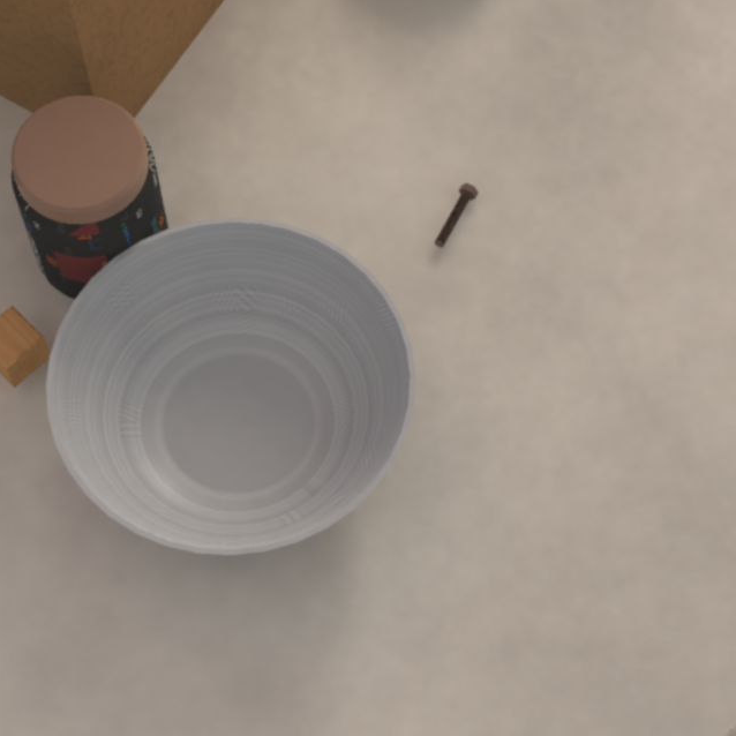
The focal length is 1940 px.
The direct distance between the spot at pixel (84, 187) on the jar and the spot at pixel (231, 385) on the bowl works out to 0.137 m.
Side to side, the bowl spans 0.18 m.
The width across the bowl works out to 0.18 m.
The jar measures 0.07 m across.
